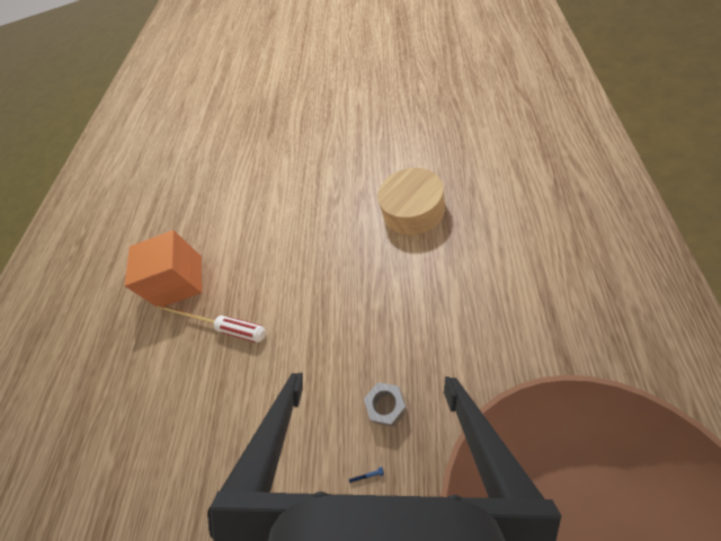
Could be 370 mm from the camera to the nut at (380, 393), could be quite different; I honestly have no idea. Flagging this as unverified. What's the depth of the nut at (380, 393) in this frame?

Approx. 278 mm.

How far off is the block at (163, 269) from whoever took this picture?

Approx. 341 mm.

